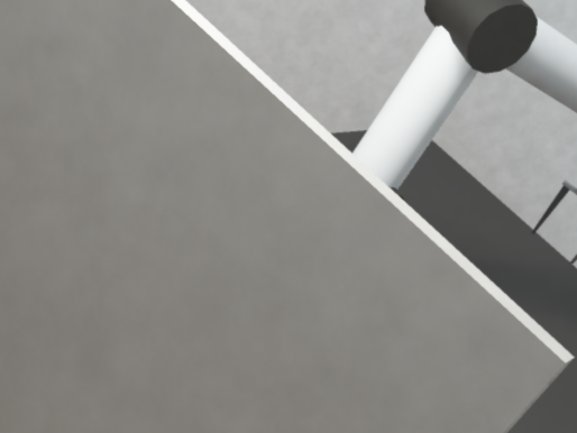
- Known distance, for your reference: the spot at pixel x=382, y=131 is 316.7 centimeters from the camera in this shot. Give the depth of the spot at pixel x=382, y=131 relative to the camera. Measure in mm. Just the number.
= 3167
